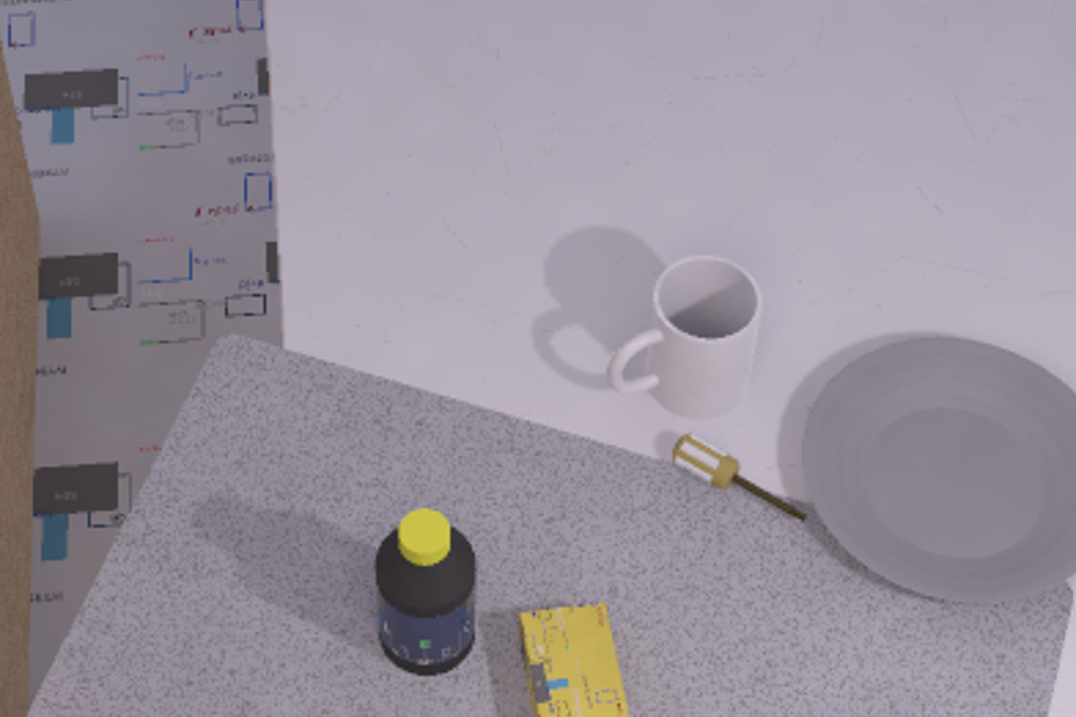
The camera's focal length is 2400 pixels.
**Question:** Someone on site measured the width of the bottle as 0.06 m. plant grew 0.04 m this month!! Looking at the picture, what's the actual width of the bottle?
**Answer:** 0.06 m

